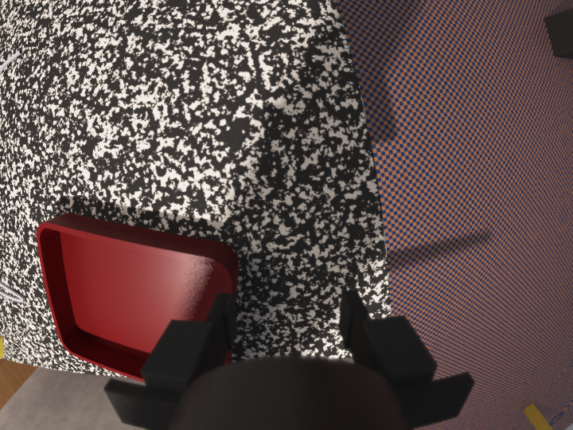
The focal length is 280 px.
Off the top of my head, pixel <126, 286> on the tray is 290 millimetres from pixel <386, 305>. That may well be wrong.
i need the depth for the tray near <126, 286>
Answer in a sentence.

That's 228 millimetres.

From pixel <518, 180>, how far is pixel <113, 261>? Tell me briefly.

About 1344 millimetres, straight-line.

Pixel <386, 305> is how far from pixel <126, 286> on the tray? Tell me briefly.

Close to 239 millimetres.

